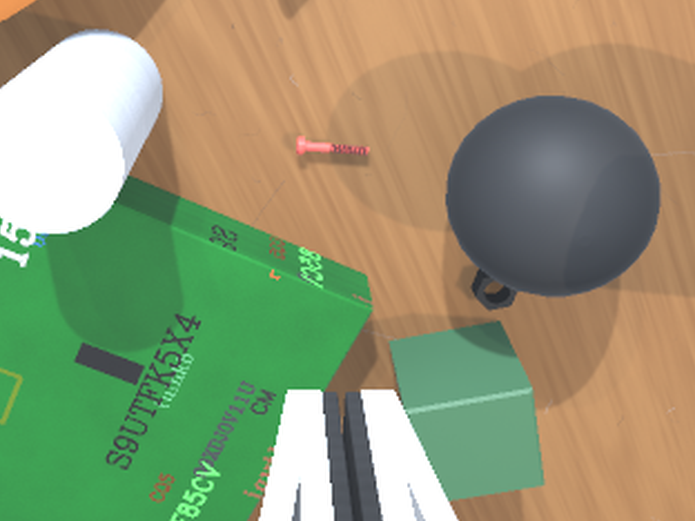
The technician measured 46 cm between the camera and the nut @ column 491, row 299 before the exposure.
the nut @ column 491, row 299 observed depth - 46 cm
